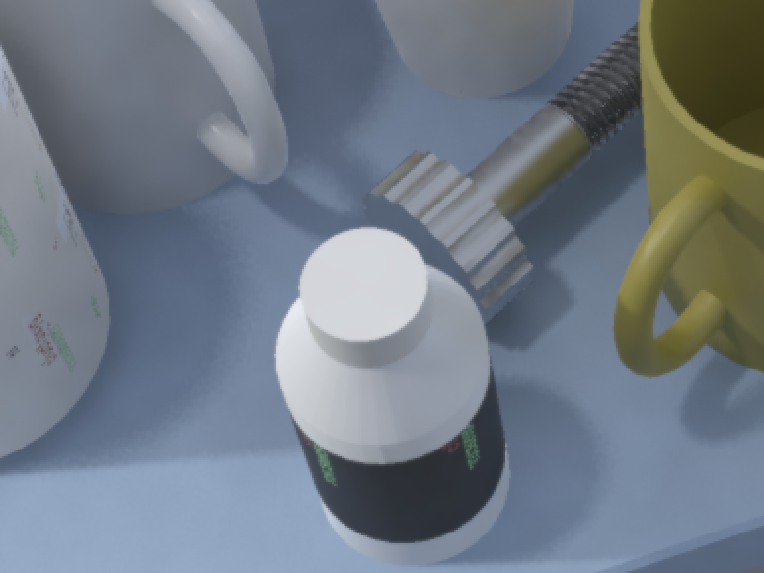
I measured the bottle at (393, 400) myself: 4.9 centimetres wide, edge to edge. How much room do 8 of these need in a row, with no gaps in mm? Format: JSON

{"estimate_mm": 392}

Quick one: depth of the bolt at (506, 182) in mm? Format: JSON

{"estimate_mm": 684}

